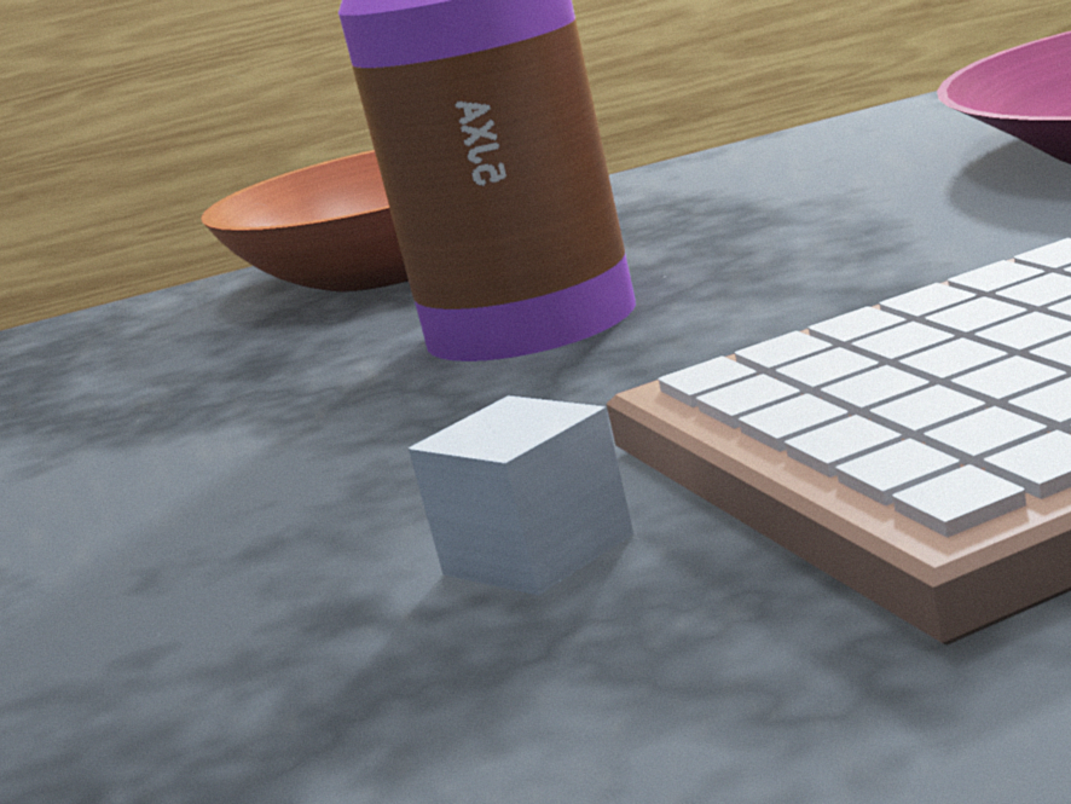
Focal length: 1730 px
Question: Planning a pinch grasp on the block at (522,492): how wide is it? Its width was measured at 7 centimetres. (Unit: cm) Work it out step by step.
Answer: True size = 7.0 cm (from the question)
Answer: 7.0 cm
